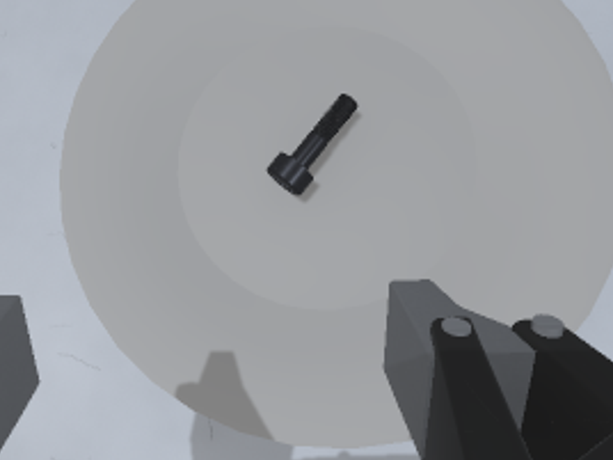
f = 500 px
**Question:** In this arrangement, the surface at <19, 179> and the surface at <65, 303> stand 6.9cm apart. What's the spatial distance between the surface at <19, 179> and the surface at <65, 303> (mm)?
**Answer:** 69 millimetres

